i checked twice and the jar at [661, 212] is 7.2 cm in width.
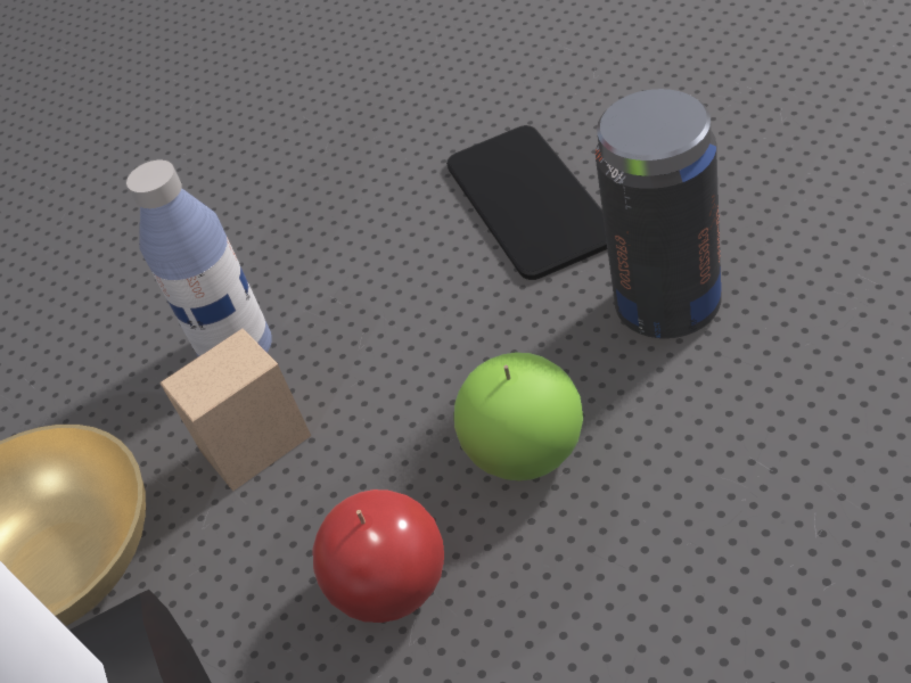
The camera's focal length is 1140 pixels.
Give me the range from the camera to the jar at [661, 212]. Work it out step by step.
Physical size = 7.2 cm (your figure)
Edge pixels: (602, 215), (718, 211)
Size in pixels = √((718 − 602)² + (215 − 211)²) = 116 px
Depth = focal length × physical size / size in pixels = 1140 × 7.2 / 116 = 70.8 cm
